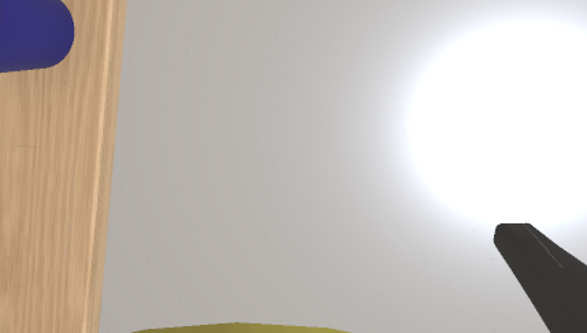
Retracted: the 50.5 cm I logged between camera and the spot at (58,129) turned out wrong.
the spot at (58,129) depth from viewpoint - 41.6 cm
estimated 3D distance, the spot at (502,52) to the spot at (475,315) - 49.9 cm
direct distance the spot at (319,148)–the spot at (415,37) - 27 cm
